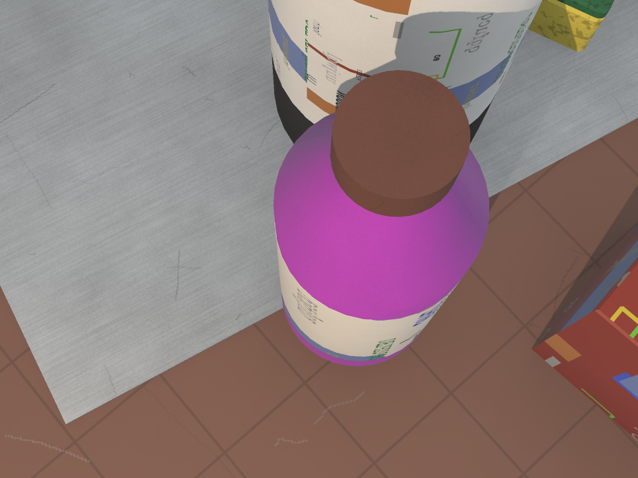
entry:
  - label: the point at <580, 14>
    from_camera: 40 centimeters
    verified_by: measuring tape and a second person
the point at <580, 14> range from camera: 40 centimeters
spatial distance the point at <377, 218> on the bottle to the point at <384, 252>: 1.3 centimeters
